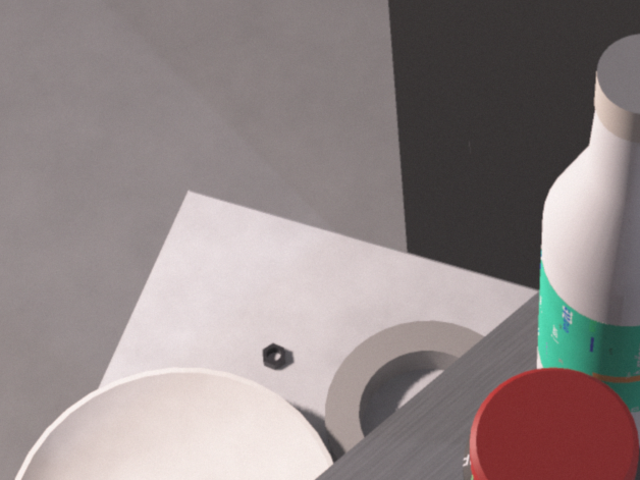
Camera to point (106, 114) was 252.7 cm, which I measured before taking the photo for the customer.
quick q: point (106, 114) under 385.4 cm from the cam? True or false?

true

